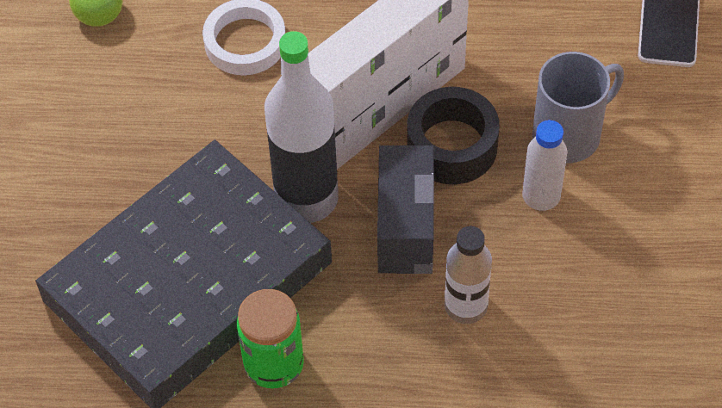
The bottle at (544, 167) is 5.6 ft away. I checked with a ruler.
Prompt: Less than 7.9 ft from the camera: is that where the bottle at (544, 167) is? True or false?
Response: true

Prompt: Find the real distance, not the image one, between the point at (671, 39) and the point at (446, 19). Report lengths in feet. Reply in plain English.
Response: Straight-line distance, the point at (671, 39) to the point at (446, 19): 0.9 ft.

